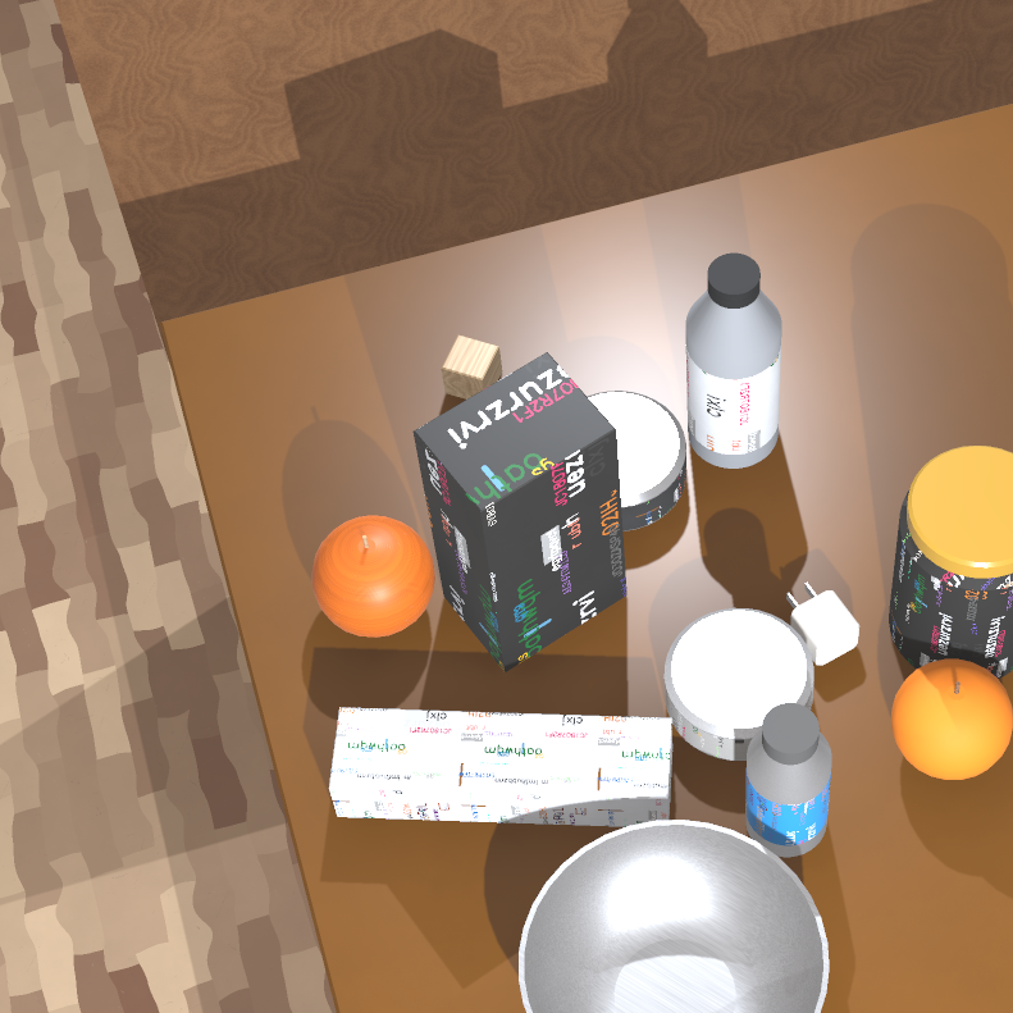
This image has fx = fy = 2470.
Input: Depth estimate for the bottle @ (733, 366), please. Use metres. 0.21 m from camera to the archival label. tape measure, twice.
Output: about 1.43 m
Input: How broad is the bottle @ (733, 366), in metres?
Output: about 0.05 m
